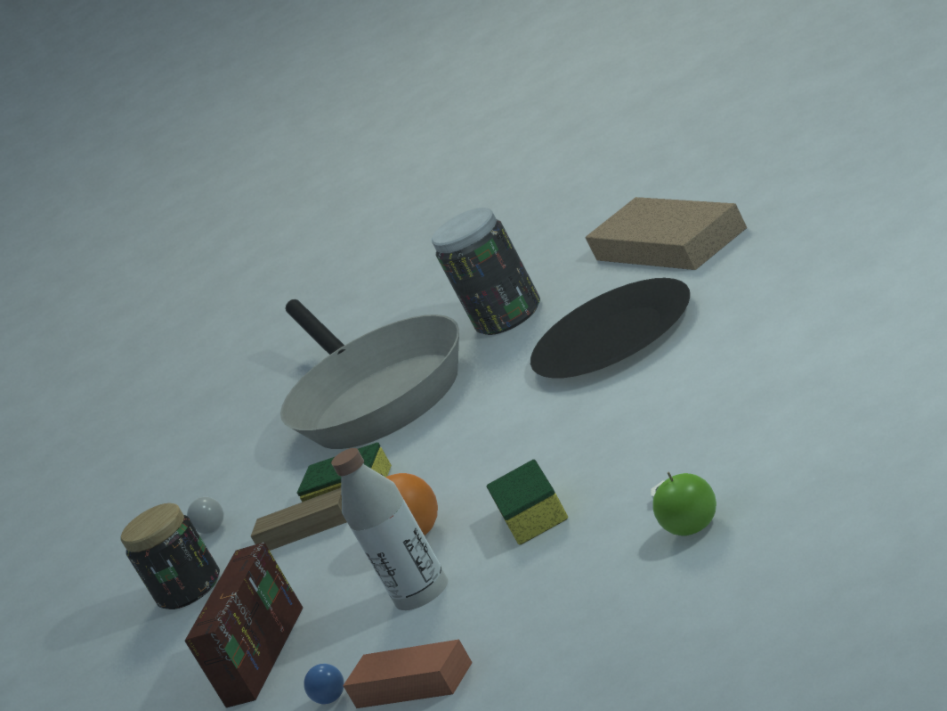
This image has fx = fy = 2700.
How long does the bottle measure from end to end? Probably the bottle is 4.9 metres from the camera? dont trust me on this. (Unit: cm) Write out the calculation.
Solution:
Depth ≈ 273.0 cm
Opposite edges: (341, 452), (427, 602)
Span in pixels = sqrt((427 - 341)^2 + (602 - 452)^2) = 173 px
True span = depth * span in pixels / focal length = 273.0 * 173 / 2700 = 17.5 cm
